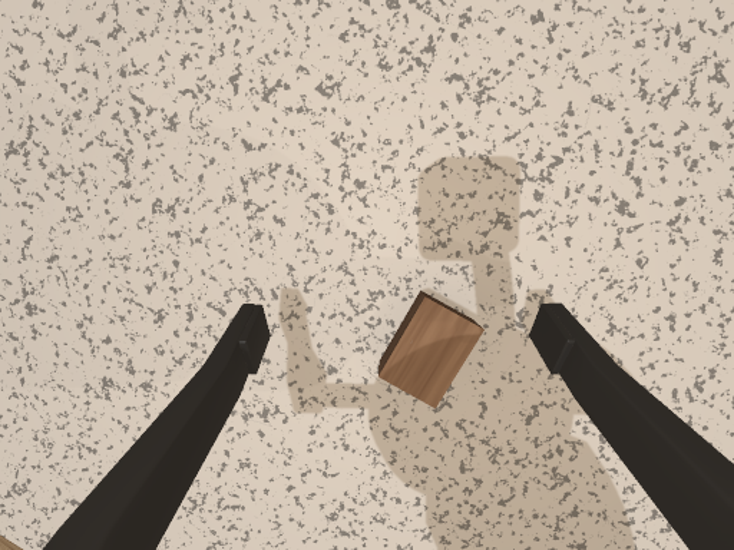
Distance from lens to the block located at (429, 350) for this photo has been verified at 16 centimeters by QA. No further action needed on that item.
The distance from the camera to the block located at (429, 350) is 16 centimeters.
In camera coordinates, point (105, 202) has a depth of 19 centimeters.
